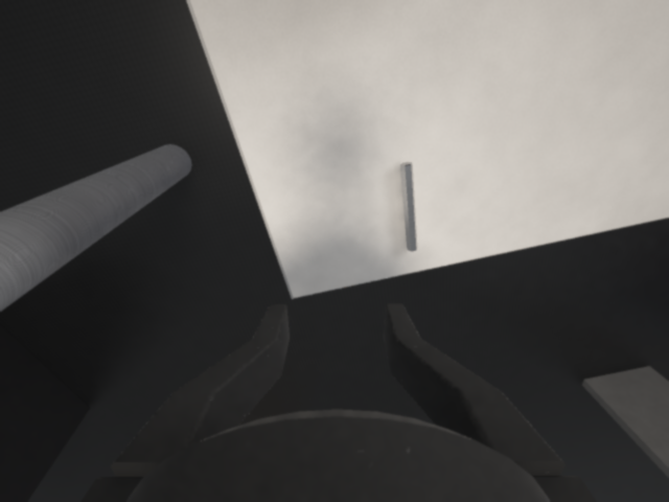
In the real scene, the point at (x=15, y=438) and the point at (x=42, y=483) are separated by 92.6 centimetres, point to point.
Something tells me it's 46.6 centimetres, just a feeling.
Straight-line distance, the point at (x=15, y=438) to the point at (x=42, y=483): 92.6 centimetres.
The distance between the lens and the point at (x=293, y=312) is 110 centimetres.
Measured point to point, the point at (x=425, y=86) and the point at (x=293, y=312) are 102.6 centimetres apart.
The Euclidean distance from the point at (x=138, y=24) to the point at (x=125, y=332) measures 97.9 centimetres.
